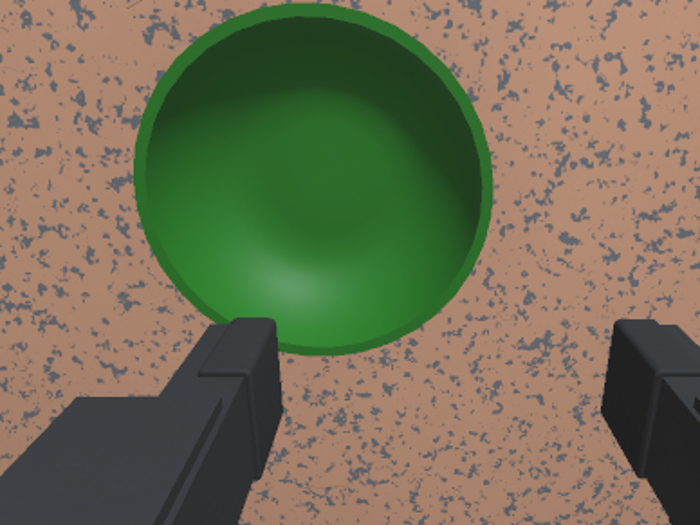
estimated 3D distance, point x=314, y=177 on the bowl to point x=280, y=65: 3.3 centimeters
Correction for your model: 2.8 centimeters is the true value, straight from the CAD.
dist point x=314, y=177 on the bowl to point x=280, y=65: 2.8 centimeters
